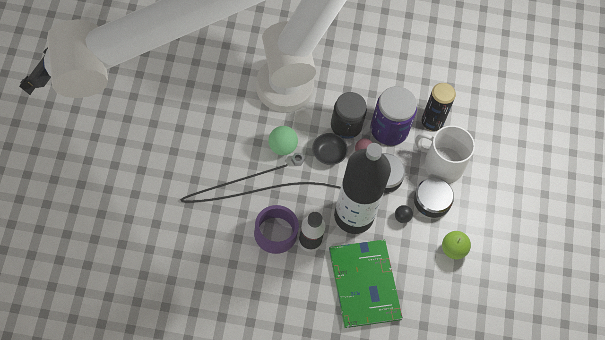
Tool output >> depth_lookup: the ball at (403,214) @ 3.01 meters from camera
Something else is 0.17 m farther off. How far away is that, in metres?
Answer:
3.18 m.
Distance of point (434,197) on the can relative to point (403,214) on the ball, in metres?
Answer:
About 0.11 m.
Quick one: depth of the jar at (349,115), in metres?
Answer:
About 3.05 m.
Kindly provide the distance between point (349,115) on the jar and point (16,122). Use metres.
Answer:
About 0.99 m.
